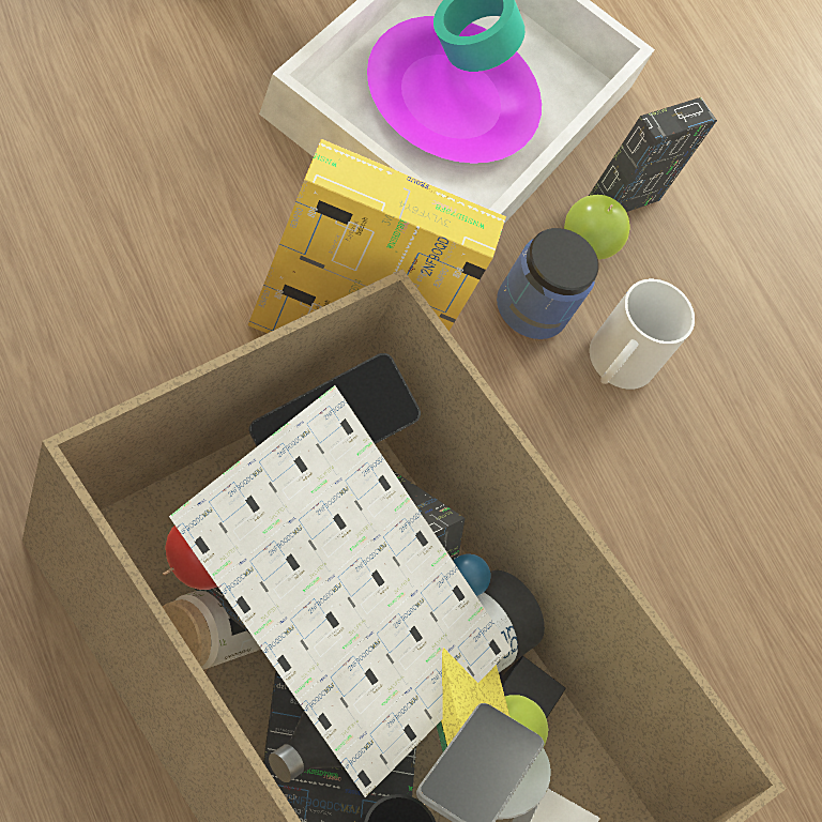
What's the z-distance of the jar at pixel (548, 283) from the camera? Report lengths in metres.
1.8
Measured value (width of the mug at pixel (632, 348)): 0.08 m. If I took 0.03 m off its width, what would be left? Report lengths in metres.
0.05
